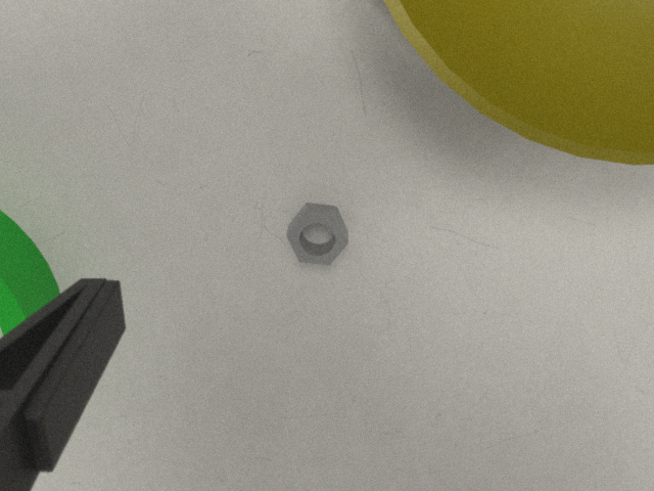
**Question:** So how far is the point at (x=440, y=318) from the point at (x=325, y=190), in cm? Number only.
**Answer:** 6

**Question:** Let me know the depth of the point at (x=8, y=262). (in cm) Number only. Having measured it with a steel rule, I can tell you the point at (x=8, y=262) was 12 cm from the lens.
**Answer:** 12

